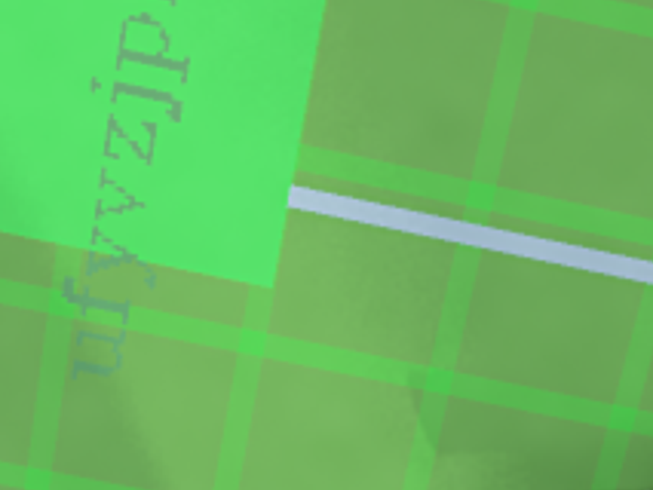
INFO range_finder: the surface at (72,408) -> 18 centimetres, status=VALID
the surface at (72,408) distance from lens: 18 centimetres.
